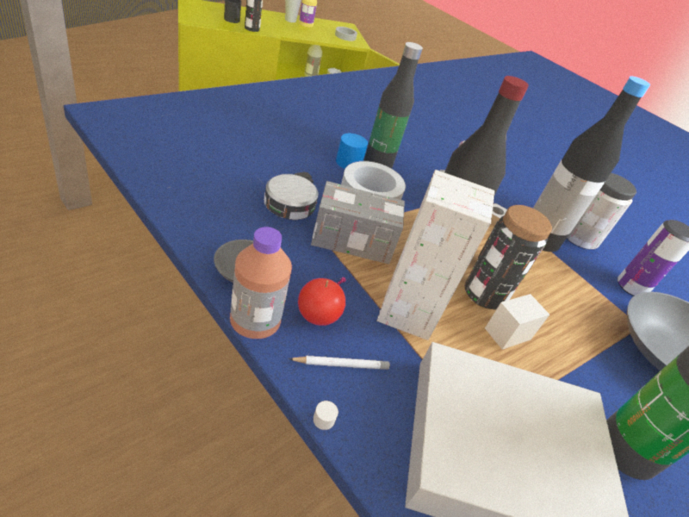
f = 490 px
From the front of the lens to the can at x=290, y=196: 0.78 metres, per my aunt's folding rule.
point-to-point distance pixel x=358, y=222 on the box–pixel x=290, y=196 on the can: 0.13 metres
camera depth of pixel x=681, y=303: 0.79 metres
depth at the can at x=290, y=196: 0.78 metres
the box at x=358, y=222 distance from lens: 0.72 metres
